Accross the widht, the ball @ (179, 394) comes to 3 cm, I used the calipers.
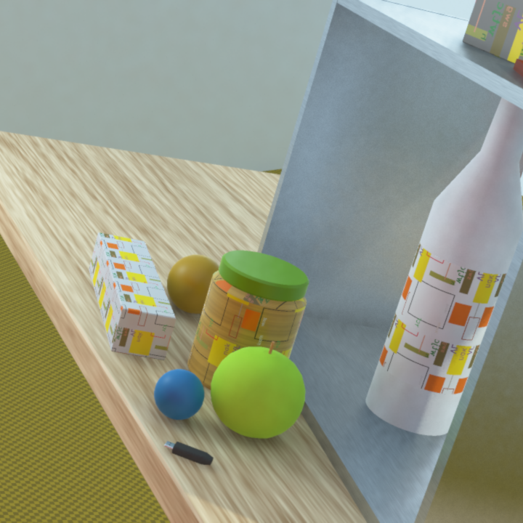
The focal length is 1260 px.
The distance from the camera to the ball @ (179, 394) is 76 cm.
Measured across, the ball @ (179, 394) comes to 3 cm.
